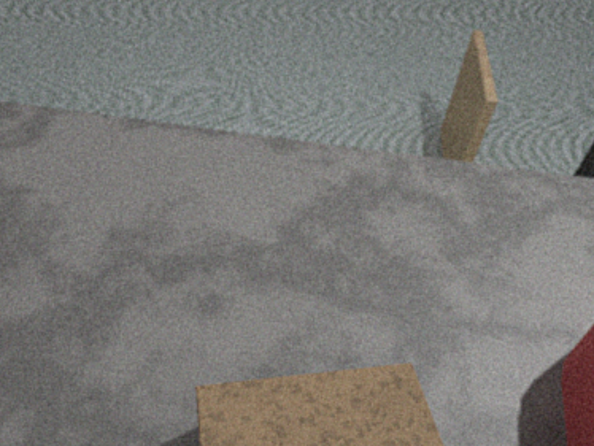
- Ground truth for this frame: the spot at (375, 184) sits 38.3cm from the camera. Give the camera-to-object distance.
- 38.3cm.
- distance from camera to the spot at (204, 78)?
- Roughly 227.3cm.
